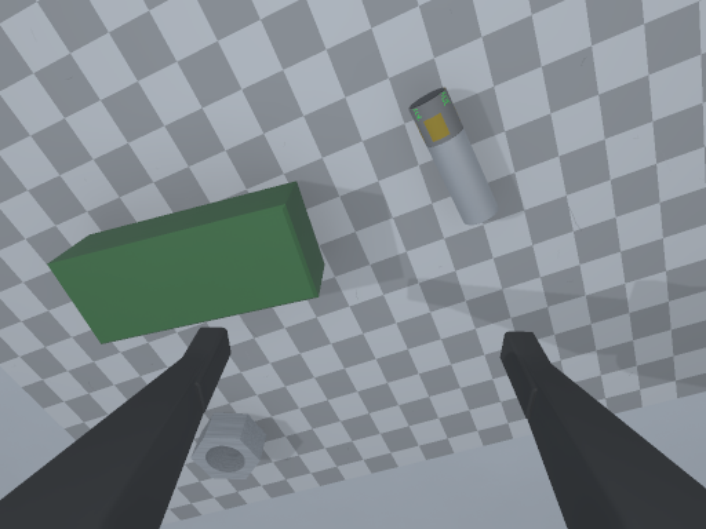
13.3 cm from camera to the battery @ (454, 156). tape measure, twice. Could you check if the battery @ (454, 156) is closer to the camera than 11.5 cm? nope
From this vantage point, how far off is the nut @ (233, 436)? That's 19.4 cm.
